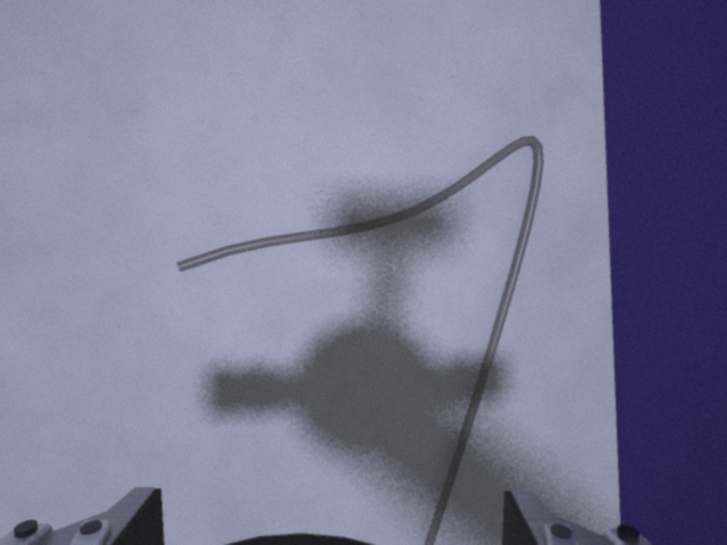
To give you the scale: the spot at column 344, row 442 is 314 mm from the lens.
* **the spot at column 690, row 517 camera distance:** 1664 mm
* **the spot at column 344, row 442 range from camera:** 314 mm
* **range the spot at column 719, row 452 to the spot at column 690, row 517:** 251 mm
